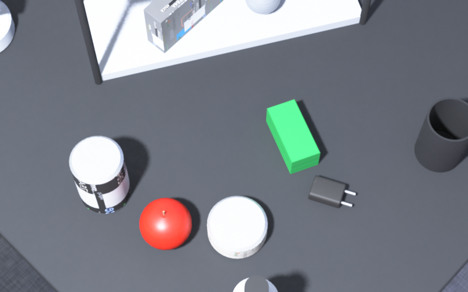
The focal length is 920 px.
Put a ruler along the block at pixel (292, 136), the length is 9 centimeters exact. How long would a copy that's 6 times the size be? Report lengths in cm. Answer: 54 centimeters
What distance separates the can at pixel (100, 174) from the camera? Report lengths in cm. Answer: Approx. 107 centimeters
